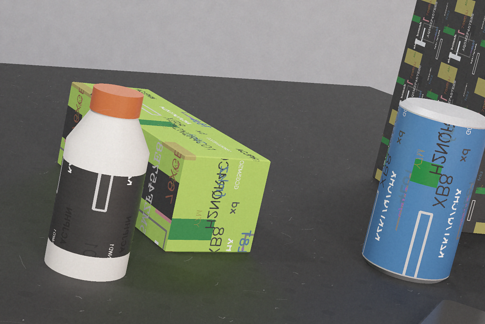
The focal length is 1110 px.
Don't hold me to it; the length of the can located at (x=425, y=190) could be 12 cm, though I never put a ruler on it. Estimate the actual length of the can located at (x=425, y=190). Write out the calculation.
Distance ≈ 79.3 cm
Edge pixels: (402, 279), (447, 103)
Size in pixels = sqrt((447 - 402)^2 + (279 - 103)^2) = 182 px
True size = distance * size in pixels / focal length = 79.3 * 182 / 1110 = 13.0 cm
